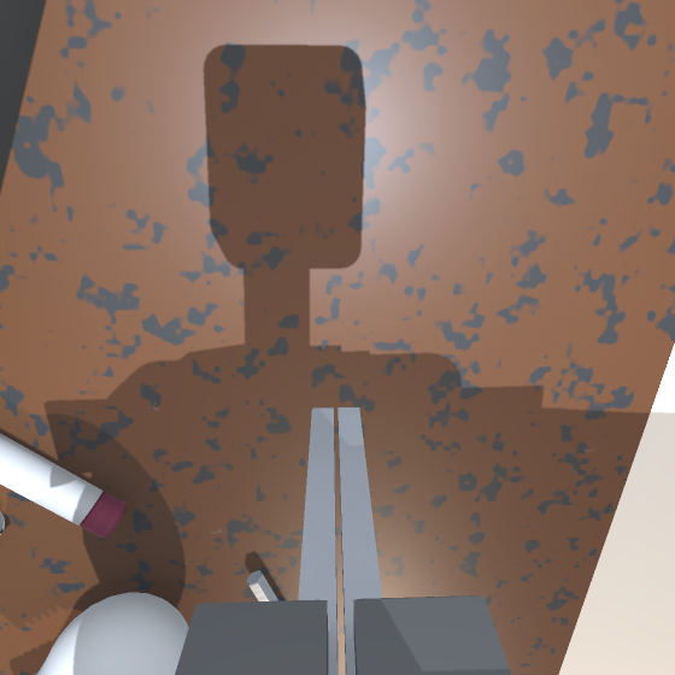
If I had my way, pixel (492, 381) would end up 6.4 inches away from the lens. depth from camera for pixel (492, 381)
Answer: 7.1 inches or so.
